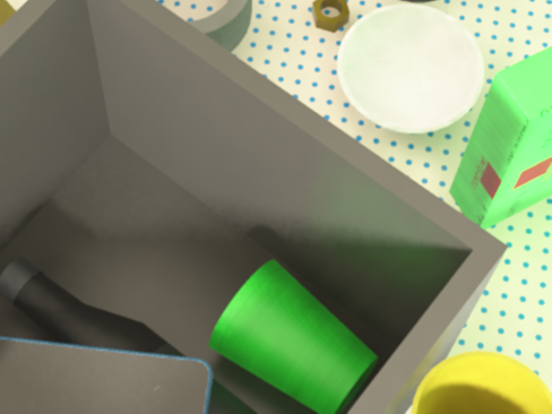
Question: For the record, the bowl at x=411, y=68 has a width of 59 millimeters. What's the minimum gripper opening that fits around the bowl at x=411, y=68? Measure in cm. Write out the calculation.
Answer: True size = 5.9 cm (from the question)
No estimate is needed, so the answer is 5.9 cm.
